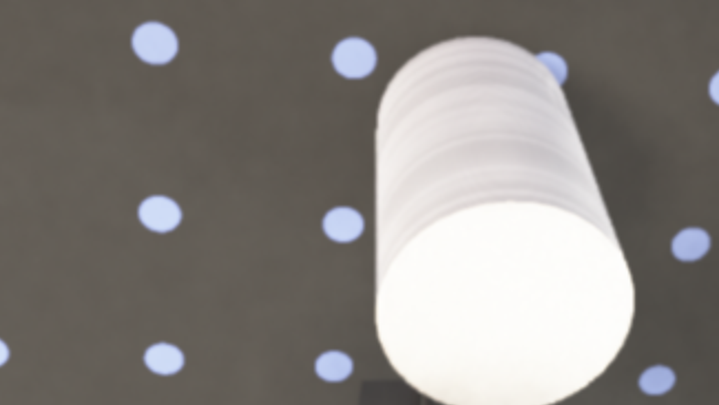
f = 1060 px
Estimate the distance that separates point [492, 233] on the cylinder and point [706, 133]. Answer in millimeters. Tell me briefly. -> About 62 millimetres apart.
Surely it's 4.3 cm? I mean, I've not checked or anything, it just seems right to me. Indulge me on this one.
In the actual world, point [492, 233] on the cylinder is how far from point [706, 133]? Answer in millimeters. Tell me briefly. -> My estimate is 62 millimetres.
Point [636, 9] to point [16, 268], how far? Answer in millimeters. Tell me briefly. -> Roughly 101 millimetres in a straight line.
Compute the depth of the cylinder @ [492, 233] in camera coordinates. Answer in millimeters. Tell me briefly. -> The camera is 108 millimetres from the cylinder @ [492, 233].
